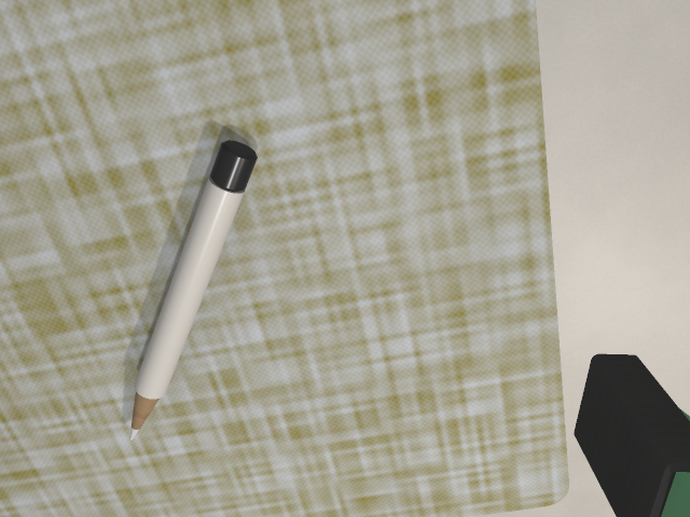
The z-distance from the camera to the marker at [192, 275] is 18.5cm.
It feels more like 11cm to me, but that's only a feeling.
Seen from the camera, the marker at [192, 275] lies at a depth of 18.5cm.
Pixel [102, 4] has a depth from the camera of 16.2cm.
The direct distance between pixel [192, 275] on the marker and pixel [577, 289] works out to 12.8cm.
